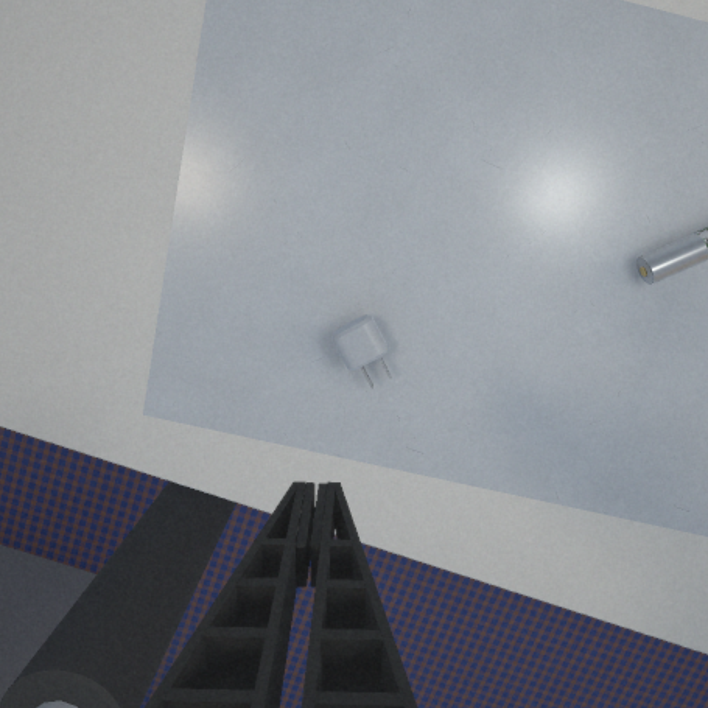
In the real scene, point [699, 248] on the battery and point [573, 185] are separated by 8 centimeters, point to point.
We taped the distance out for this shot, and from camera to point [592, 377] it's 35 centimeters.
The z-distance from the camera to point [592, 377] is 35 centimeters.
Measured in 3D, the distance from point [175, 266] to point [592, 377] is 27.4 centimeters.
